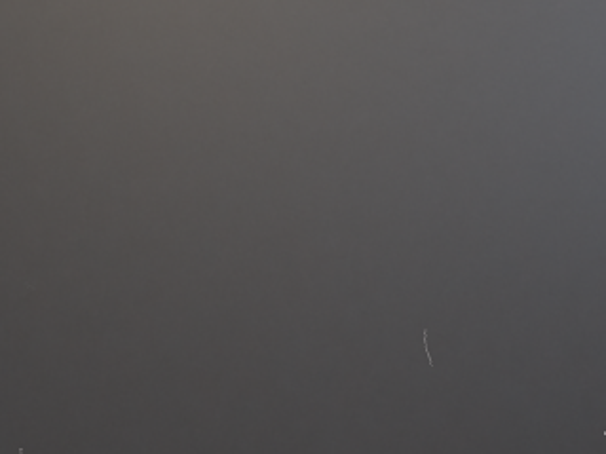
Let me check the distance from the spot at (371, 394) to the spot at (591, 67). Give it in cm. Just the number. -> 9.4
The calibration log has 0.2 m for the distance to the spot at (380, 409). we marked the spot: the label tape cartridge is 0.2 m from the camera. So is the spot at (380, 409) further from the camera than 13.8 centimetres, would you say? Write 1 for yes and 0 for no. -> 1
